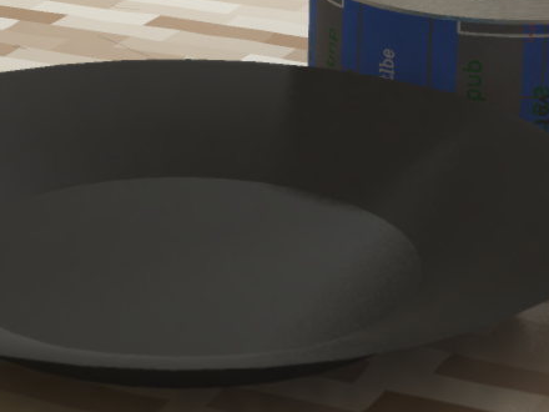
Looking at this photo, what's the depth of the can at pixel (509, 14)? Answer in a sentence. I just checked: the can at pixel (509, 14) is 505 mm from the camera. The distance from the camera to the can at pixel (509, 14) is 505 mm.
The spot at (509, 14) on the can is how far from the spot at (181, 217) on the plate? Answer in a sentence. The vector from the spot at (181, 217) on the plate to the spot at (509, 14) on the can has a length of 87 mm.
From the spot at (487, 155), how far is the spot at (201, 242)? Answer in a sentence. Taking depth into account, the spot at (487, 155) and the spot at (201, 242) are 61 mm apart.
